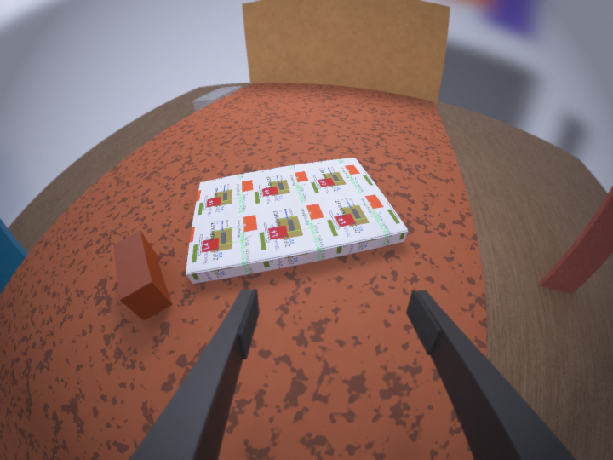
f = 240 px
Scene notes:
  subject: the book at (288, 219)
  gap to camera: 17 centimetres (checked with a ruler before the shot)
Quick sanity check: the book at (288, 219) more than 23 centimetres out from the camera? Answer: no
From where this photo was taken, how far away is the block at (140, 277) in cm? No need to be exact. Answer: 12 centimetres
